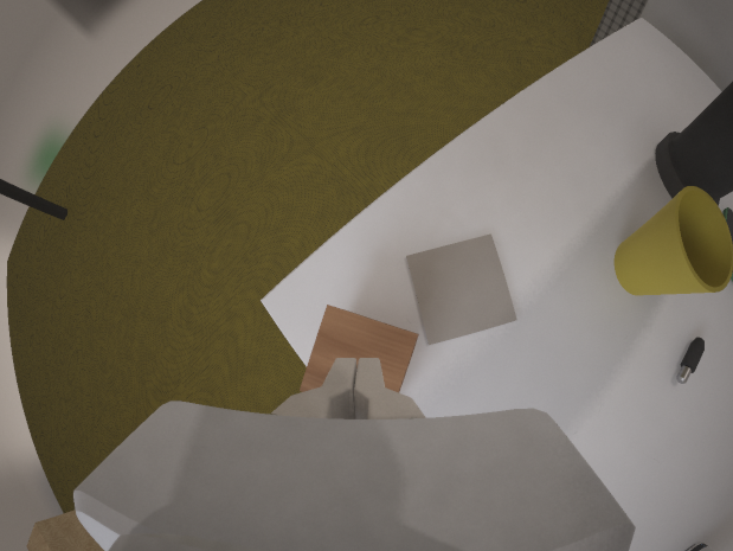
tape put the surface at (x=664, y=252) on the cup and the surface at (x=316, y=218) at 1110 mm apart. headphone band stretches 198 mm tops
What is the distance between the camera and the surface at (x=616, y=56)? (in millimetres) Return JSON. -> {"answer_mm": 185}
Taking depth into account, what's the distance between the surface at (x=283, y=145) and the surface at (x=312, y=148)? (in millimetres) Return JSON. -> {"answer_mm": 150}
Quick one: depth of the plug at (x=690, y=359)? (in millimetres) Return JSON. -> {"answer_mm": 120}
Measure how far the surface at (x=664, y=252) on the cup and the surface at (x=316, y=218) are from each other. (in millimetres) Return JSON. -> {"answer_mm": 1110}
